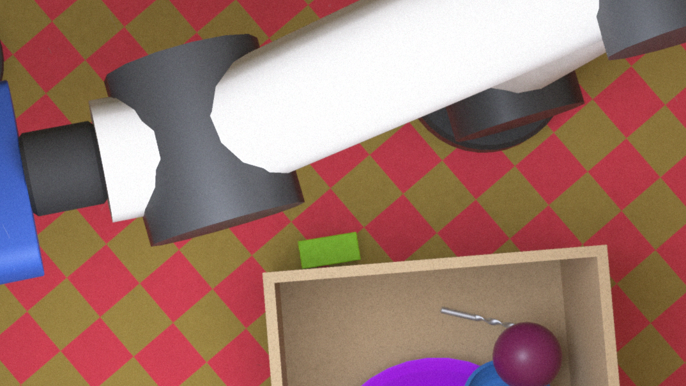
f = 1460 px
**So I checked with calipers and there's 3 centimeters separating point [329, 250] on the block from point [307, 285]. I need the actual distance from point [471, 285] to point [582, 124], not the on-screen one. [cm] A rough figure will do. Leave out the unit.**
14

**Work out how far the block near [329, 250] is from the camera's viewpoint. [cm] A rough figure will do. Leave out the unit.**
101

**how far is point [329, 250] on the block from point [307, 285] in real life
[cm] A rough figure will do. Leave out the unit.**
3

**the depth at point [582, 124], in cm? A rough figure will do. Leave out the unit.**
103

